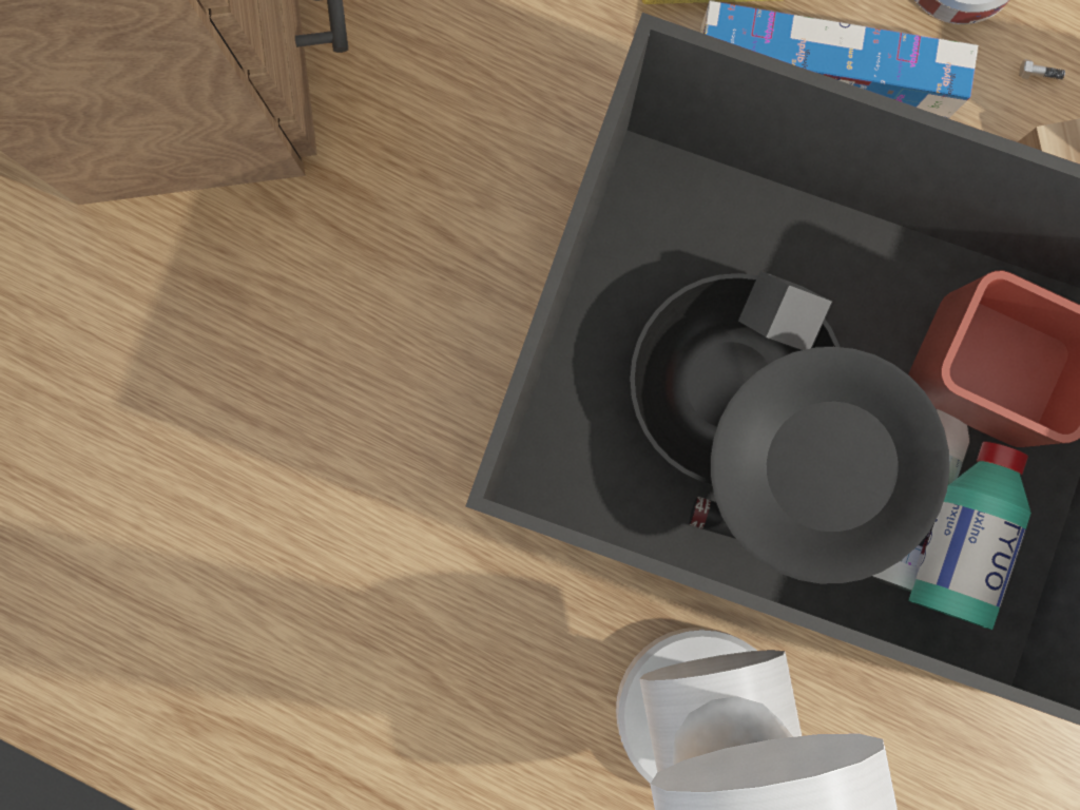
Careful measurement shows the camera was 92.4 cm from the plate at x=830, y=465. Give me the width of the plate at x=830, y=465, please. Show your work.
Depth = 92.4 cm (as stated)
Endpoints: (711, 465), (948, 465)
Size in pixels = 948 − 711 = 237 px
Focal length ≈ 1460 px
Actual size = depth × size in pixels ÷ focal length = 92.4 × 237 ÷ 1460 = 15.0 cm
